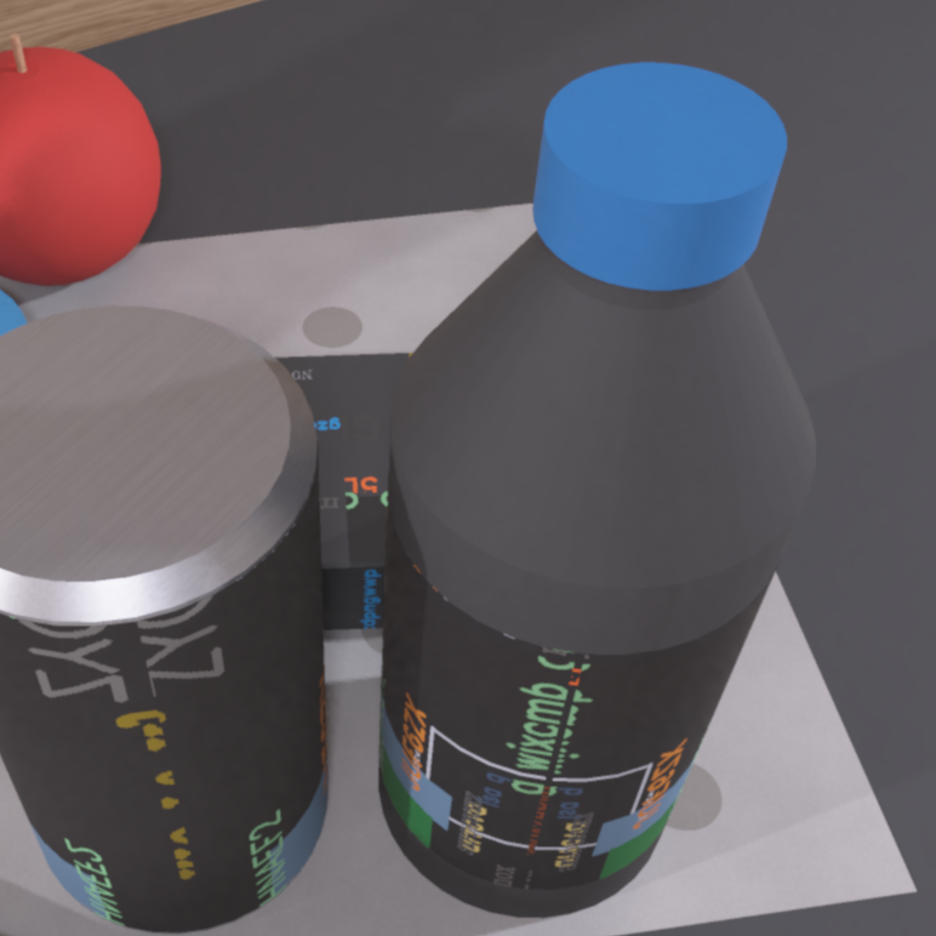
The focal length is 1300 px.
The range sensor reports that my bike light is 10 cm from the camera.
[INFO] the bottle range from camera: 18 cm
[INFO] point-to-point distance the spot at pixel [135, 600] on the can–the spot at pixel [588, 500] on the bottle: 6.5 cm
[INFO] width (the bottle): 6.4 cm
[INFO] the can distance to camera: 18.3 cm
